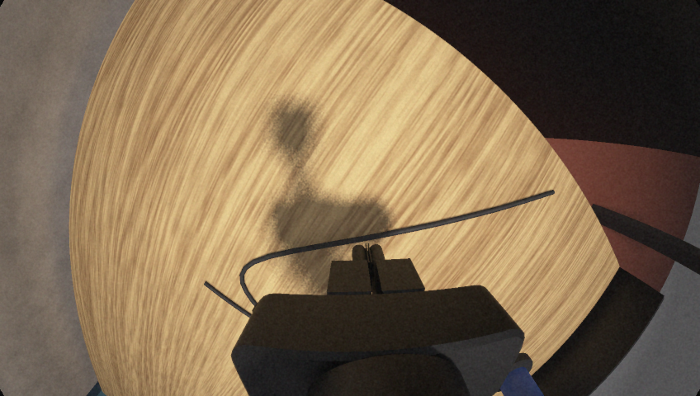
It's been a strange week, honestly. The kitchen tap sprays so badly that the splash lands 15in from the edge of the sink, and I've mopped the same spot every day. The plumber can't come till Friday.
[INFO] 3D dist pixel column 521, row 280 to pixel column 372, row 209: 9in
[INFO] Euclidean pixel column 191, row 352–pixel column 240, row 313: 6in
